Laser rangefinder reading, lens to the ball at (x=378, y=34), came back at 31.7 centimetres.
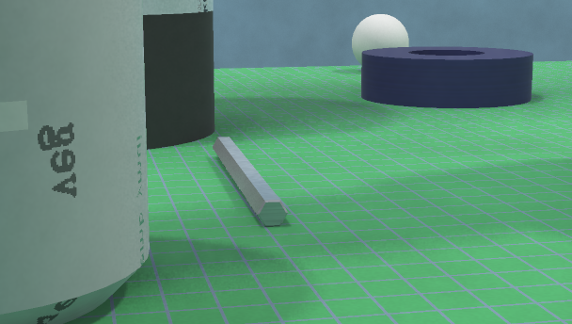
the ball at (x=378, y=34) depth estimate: 31.7 centimetres.
